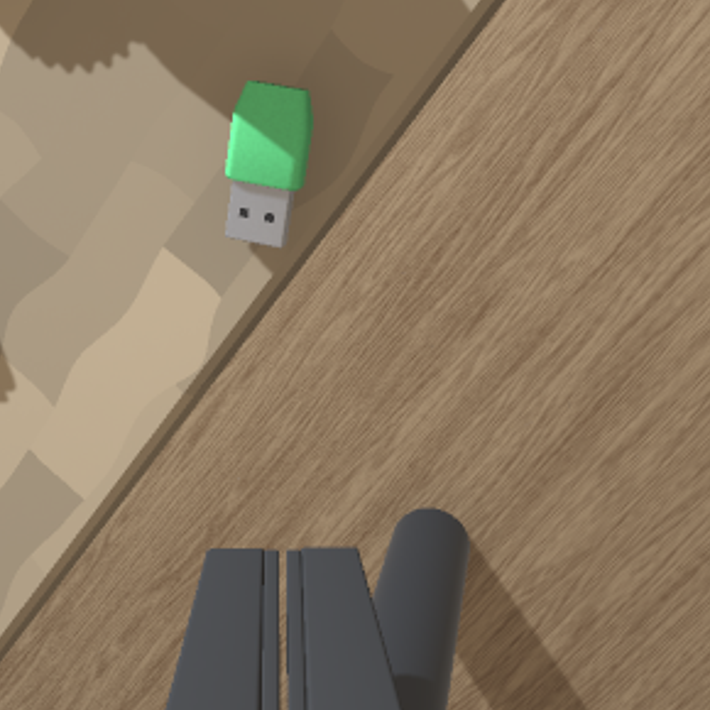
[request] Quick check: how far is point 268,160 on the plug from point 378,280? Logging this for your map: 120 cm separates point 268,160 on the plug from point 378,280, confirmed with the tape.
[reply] 120 cm.
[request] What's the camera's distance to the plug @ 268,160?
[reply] 25.6 cm.
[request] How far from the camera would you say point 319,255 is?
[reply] 145.8 cm.
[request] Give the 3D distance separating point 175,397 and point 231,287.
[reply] 3.8 cm.
